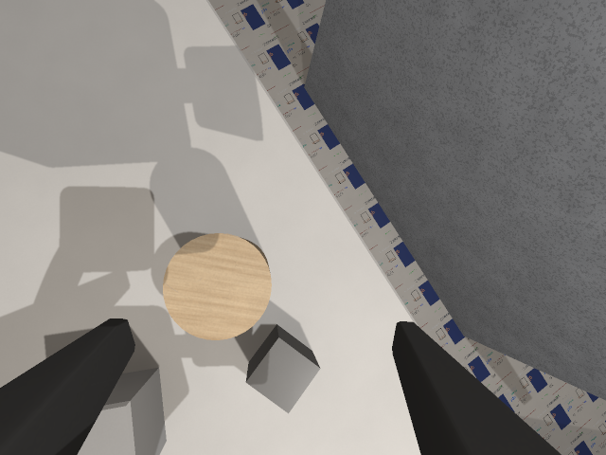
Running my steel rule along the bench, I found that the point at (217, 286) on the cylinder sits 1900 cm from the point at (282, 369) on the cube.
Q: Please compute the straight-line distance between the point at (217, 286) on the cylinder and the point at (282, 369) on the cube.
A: About 6.9 cm, going by the photo. Is 1900 cm a typo?
